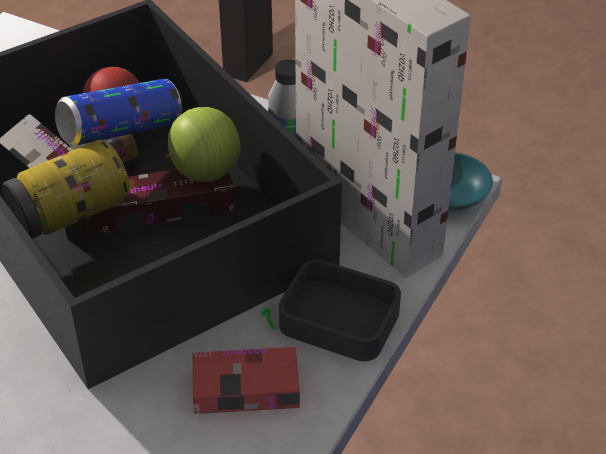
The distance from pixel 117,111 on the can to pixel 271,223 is 228mm.
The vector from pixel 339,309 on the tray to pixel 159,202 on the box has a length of 236mm.
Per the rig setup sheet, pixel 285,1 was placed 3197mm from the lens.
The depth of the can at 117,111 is 1244mm.
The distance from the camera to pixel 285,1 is 3197mm.
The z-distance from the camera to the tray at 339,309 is 1202mm.
